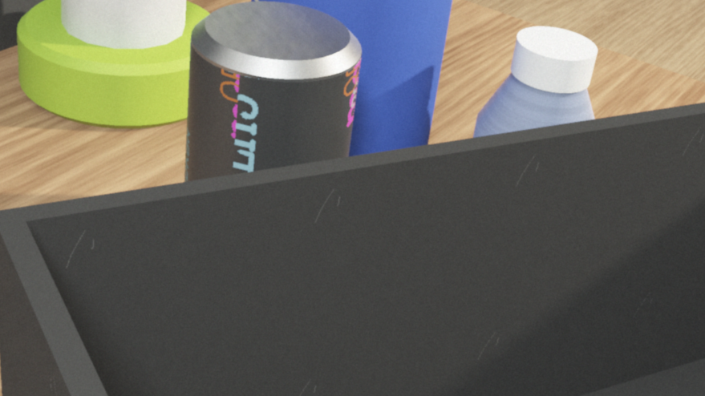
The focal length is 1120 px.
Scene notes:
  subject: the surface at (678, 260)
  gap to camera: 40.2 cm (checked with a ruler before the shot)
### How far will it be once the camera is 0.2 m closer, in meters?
0.202 m.

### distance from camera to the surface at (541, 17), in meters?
Approximately 3.062 m.

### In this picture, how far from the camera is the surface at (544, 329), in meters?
Approximately 0.386 m.

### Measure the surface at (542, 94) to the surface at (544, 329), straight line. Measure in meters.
Approximately 0.086 m.

